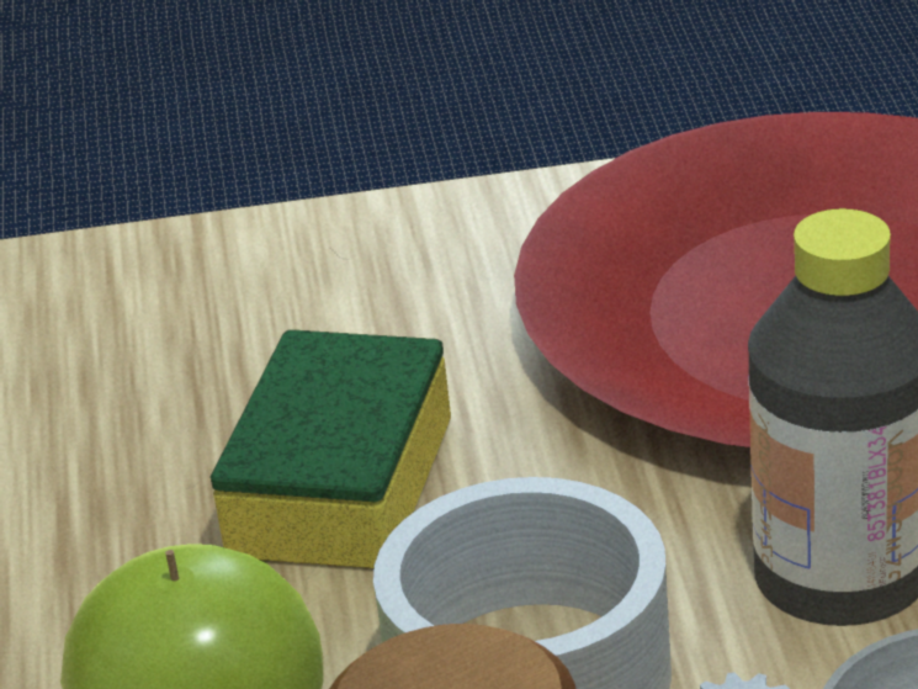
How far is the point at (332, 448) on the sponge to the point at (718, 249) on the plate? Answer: 0.221 meters.
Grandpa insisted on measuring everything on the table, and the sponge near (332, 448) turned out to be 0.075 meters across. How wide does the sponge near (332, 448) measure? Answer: 0.075 meters.
